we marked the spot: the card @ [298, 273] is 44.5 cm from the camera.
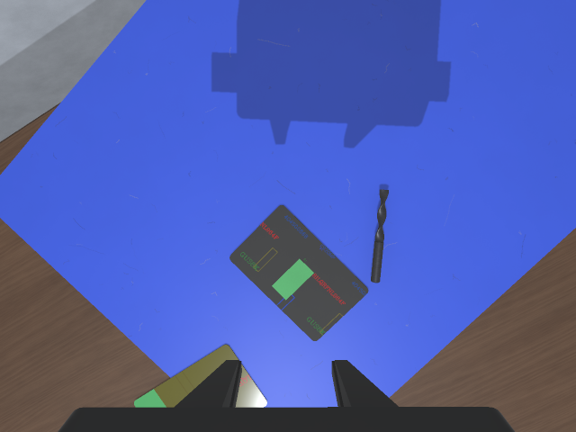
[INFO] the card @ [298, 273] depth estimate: 44.5 cm
